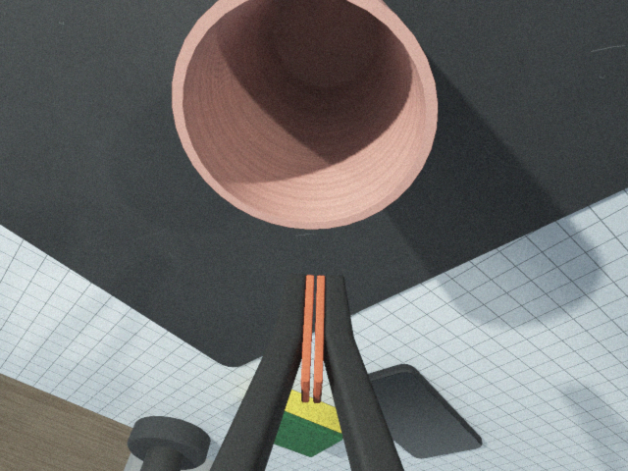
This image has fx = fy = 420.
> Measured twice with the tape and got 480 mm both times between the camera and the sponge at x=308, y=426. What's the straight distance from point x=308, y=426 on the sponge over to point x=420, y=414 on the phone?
132 mm
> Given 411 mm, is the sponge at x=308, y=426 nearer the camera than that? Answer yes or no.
no
